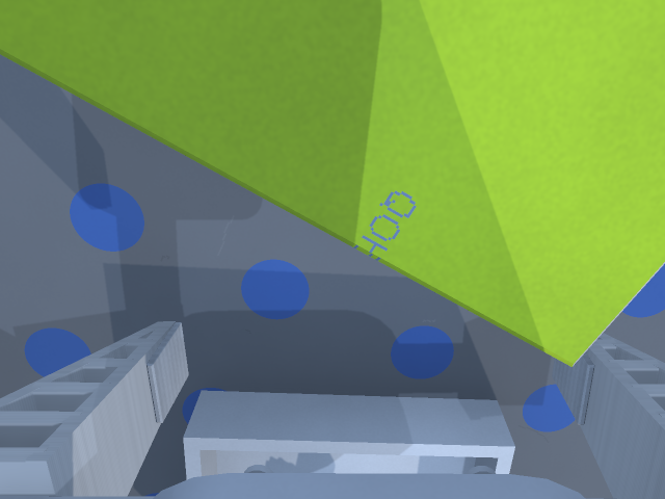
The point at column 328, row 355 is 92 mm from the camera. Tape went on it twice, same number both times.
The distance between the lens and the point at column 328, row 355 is 92 mm.
